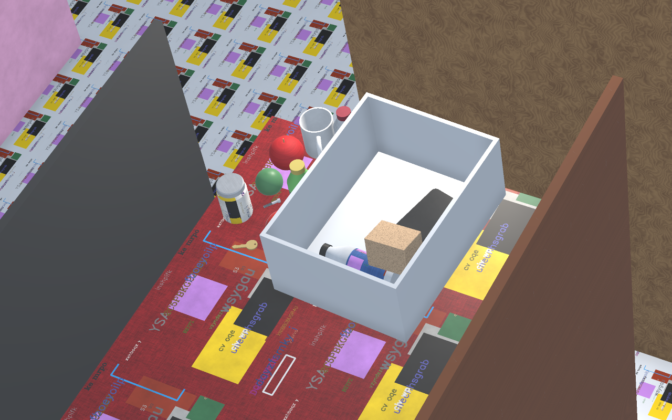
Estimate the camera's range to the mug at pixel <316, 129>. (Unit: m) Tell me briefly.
The range from the camera to the mug at pixel <316, 129> is 4.02 meters.
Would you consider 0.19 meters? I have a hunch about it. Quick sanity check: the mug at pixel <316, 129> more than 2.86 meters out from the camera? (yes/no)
Yes
